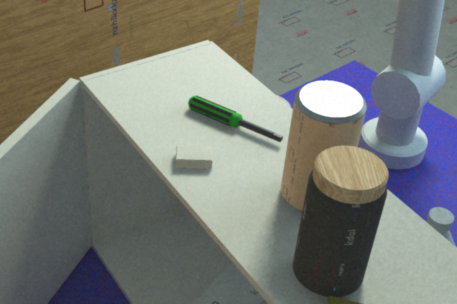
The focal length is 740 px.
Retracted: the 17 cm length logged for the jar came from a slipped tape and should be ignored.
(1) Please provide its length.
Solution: 13.6 cm.
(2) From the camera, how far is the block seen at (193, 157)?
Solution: 78.3 cm.
